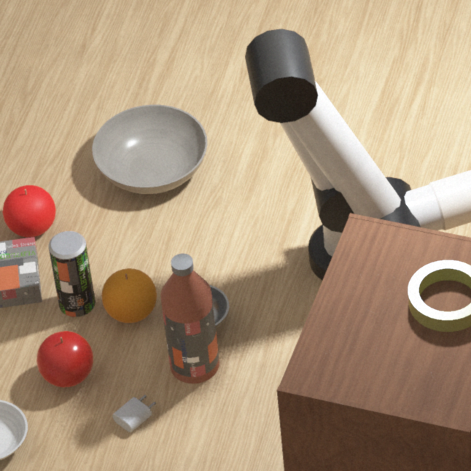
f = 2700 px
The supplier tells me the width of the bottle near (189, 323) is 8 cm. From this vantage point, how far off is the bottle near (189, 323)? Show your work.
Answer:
Physical span ≈ 8.0 cm (from the question)
Edge pixels: (164, 321), (213, 315)
Span in pixels = √((213 - 164)² + (321 - 315)²) = 49 px
Depth = focal length × physical span / span in pixels = 2700 × 8.0 / 49 = 440.8 cm
